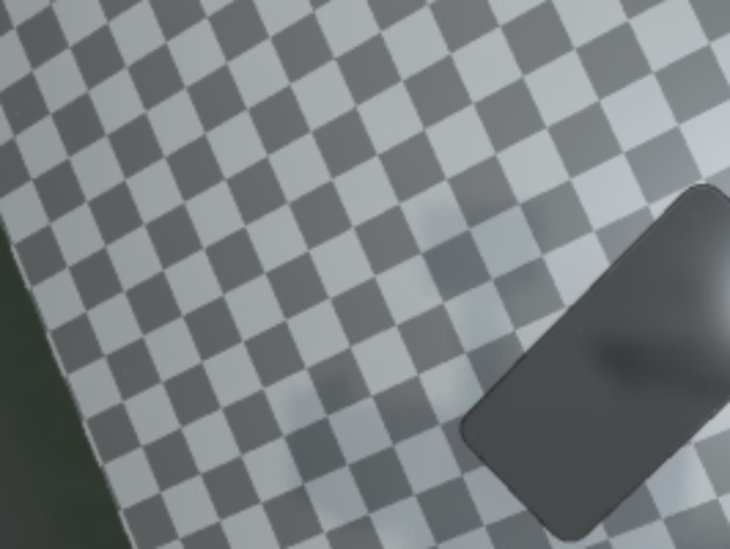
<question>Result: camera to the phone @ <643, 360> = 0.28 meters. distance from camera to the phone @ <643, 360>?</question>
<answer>Depth: 0.28 meters.</answer>
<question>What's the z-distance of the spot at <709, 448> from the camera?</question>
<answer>The depth is 0.277 meters.</answer>
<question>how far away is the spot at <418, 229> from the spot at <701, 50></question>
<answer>Straight line: 0.115 meters.</answer>
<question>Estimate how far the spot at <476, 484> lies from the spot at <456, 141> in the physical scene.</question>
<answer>It comes to 0.125 meters.</answer>
